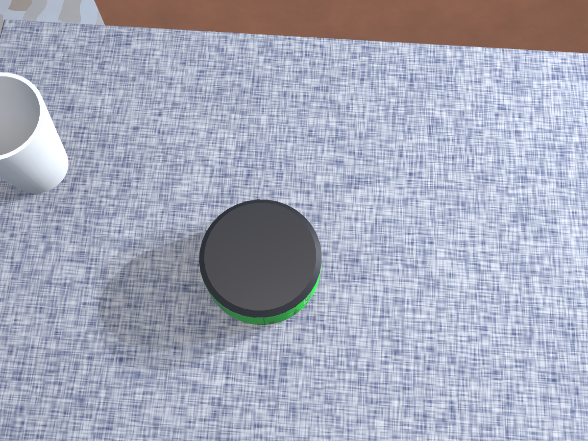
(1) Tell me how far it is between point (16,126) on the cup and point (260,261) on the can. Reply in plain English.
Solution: Around 21.3 cm, point to point.
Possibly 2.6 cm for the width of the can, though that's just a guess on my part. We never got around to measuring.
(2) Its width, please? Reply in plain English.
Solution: 8.4 cm or so.
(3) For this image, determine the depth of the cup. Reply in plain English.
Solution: Its depth is about 51 cm.
